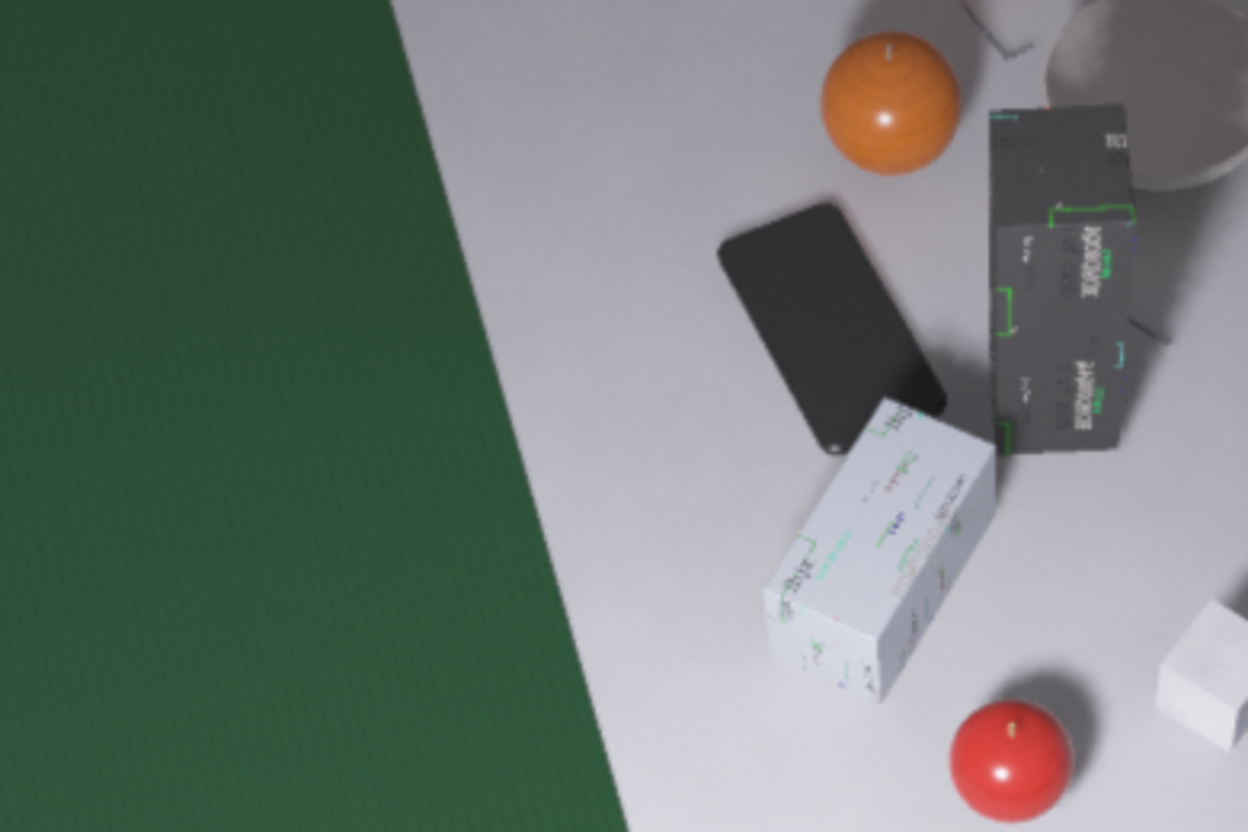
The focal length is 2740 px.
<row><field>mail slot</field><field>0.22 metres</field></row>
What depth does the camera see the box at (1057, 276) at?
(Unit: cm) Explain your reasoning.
Real size ≈ 6.8 cm
Opposite edges: (990, 280), (1131, 280)
Size in the image = 1131 - 990 = 141 px
Distance from the camera = focal length · real size / size in the image = 2740 · 6.8 / 141 = 132.1 cm
